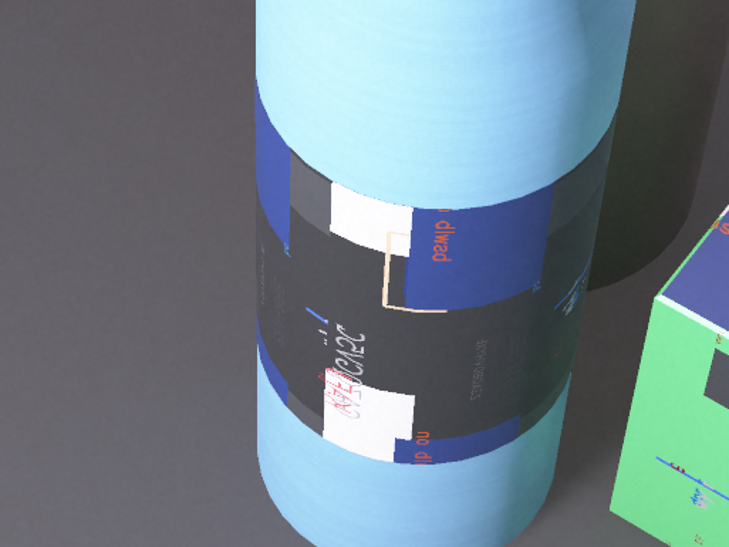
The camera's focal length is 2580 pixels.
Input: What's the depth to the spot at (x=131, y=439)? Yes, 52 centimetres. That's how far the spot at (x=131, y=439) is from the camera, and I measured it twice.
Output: It's 52 centimetres.
